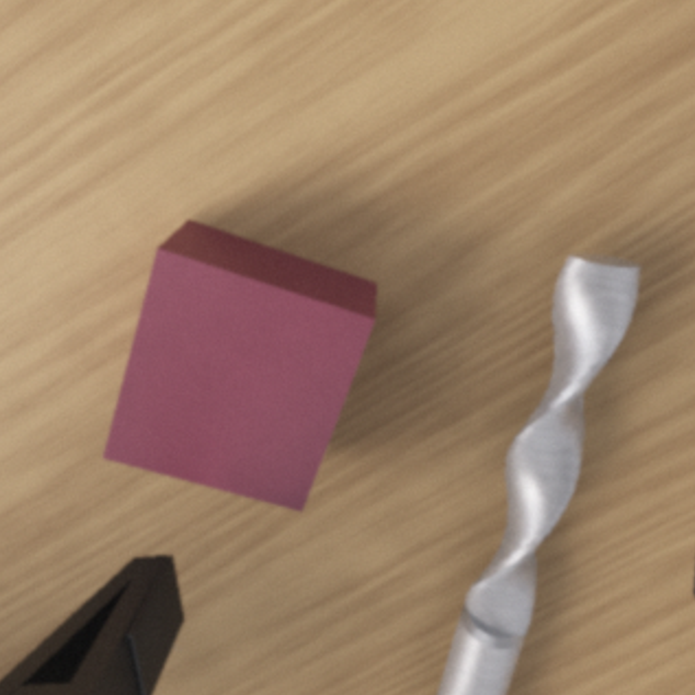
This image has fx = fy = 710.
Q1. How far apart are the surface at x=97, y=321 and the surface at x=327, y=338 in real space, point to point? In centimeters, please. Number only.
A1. 3.9

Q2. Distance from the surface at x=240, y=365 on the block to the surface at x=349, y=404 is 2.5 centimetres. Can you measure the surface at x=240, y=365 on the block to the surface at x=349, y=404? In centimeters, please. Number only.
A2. 2.5

